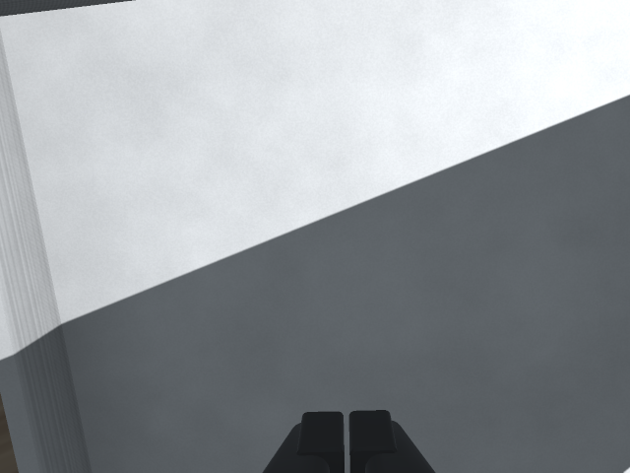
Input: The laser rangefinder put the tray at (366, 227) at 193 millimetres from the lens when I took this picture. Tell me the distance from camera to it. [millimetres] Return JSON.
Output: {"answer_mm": 193}
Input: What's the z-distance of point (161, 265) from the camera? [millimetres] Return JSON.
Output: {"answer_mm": 199}
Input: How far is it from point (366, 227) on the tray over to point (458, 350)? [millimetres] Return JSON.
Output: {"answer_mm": 56}
